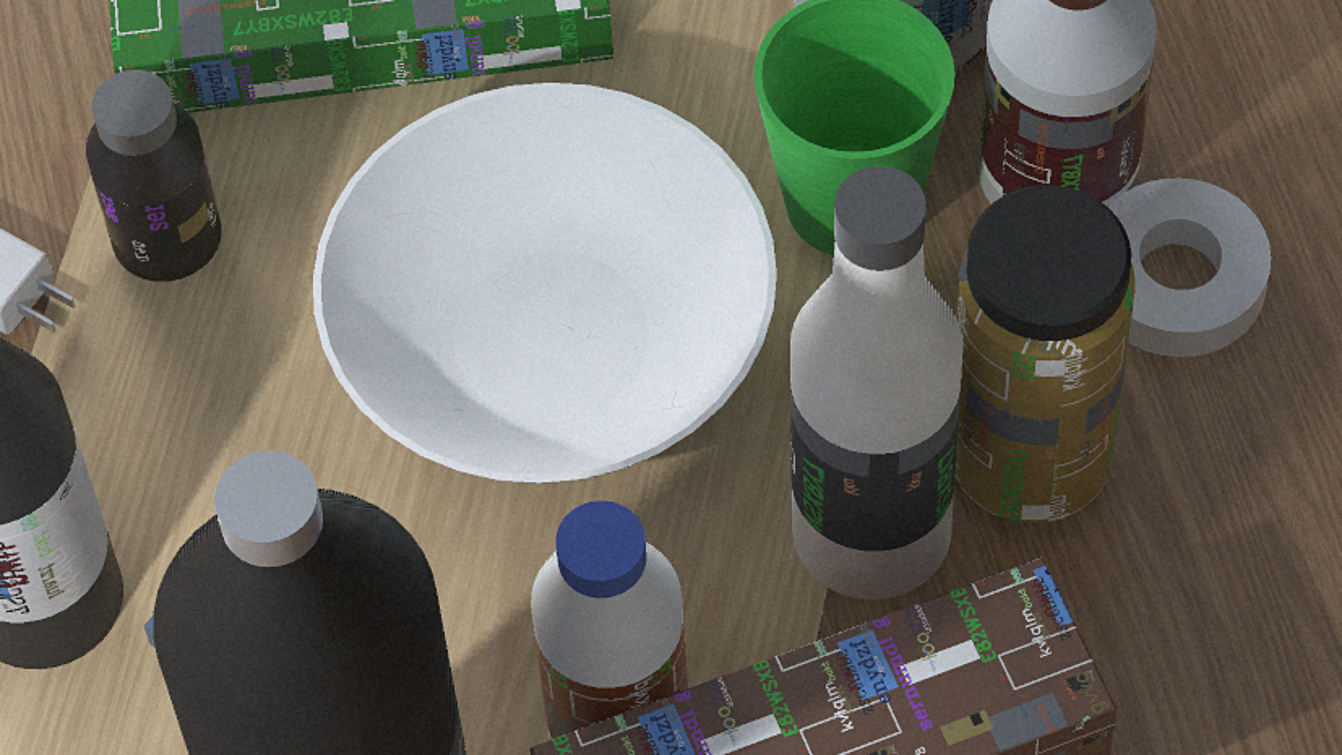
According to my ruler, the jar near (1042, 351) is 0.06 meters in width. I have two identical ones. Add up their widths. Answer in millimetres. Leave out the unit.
120
